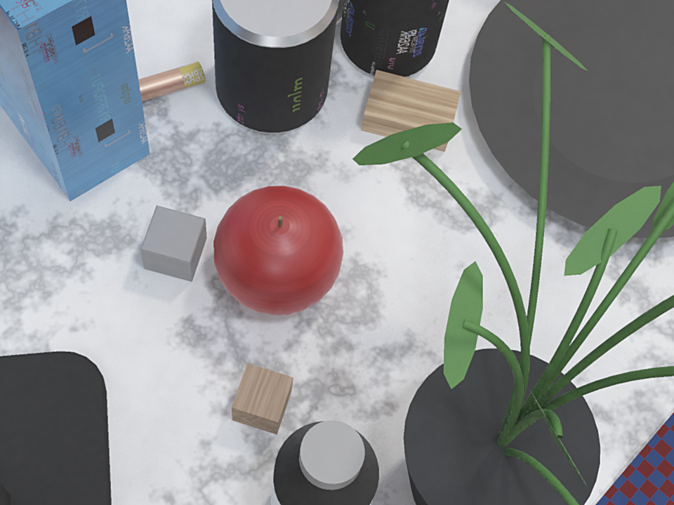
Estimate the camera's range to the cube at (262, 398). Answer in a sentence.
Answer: Its depth is about 26.8 inches.
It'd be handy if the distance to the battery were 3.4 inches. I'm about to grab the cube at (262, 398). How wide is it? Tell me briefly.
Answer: Approximately 1.1 inches.
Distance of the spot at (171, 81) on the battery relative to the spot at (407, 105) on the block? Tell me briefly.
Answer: Roughly 6 inches.
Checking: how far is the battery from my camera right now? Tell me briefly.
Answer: Estimated at 30.5 inches.
